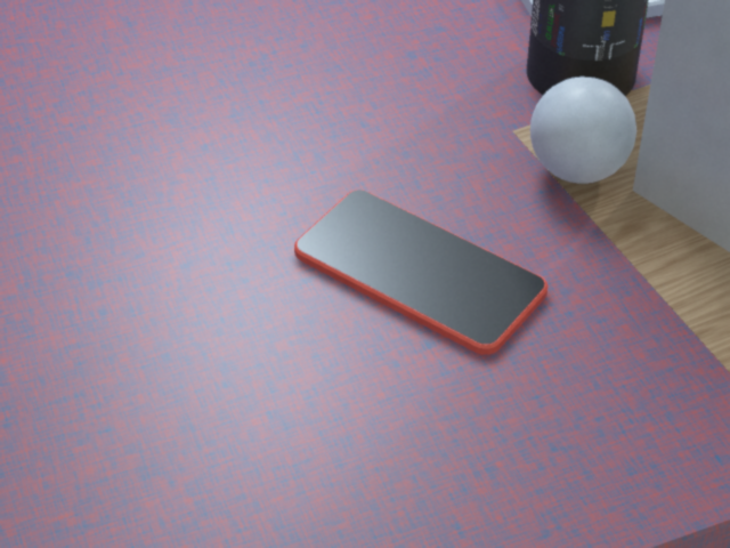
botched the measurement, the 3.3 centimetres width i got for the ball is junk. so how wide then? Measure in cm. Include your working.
Distance ≈ 97.6 cm
Edges: (530, 130), (635, 130)
Size in pixels = 635 - 530 = 105 px
Focal length ≈ 1570 px
Real size = distance * size in pixels / focal length = 97.6 * 105 / 1570 = 6.5 cm
